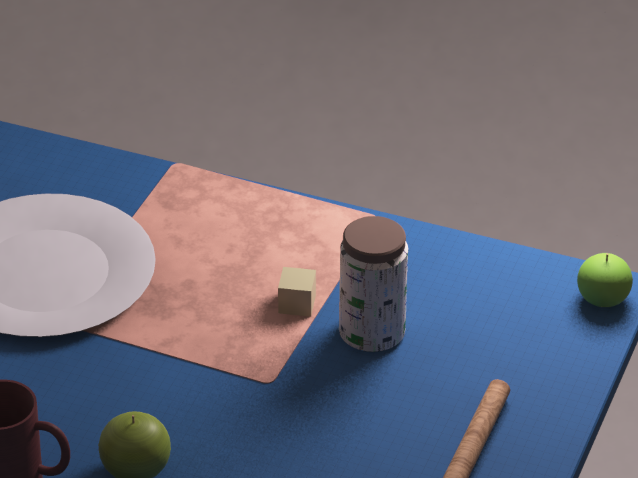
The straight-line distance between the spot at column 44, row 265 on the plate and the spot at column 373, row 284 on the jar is 1.4 feet.
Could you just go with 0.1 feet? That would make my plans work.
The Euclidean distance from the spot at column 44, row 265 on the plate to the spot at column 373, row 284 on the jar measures 1.4 feet.
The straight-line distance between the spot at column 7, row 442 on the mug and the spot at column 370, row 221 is 1.6 feet.
